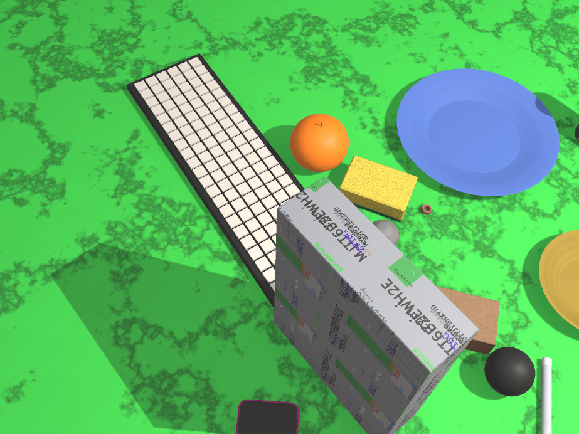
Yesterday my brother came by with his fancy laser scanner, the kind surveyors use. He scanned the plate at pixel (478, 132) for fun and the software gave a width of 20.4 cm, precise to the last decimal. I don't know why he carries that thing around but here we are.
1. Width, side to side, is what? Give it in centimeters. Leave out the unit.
20.4
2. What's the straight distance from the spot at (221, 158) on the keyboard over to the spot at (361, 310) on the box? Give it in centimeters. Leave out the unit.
37.4
